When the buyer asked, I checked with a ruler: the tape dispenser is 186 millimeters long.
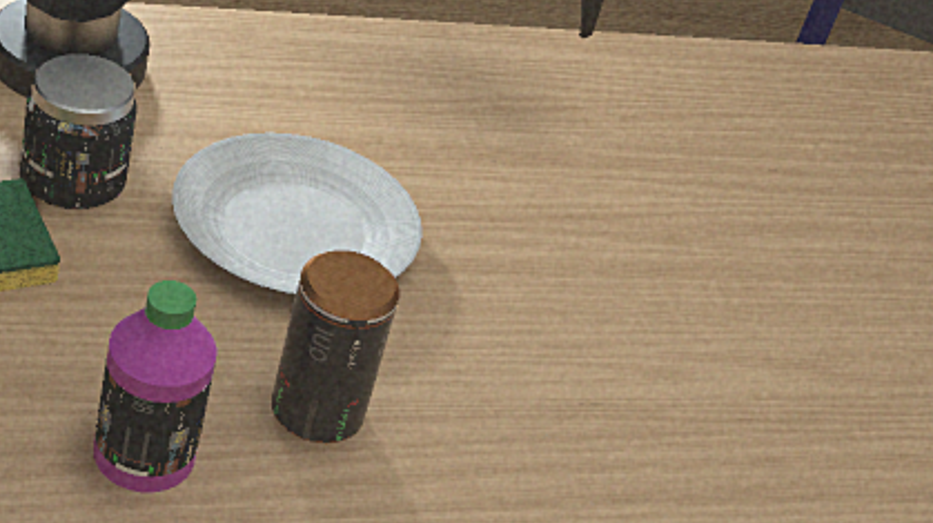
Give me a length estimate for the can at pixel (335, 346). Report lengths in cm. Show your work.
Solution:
Depth: about 102.4 cm
Edge pixels: (311, 439), (358, 253)
Span in pixels = sqrt((358 - 311)^2 + (439 - 253)^2) = 192 px
Focal length: about 1540 px
Physical span = depth * span in pixels / focal length = 102.4 * 192 / 1540 = 12.8 cm
